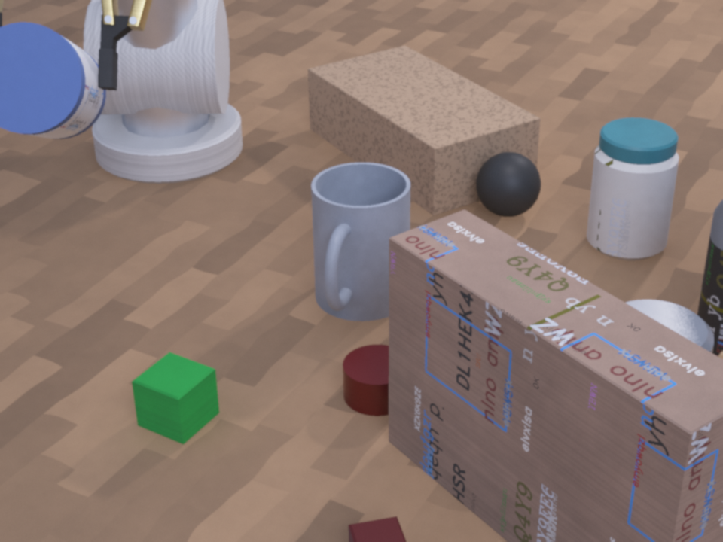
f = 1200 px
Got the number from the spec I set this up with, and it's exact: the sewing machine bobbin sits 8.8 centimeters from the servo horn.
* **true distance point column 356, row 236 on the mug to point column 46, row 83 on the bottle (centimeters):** 28.1
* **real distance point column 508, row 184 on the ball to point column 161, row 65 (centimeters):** 32.9
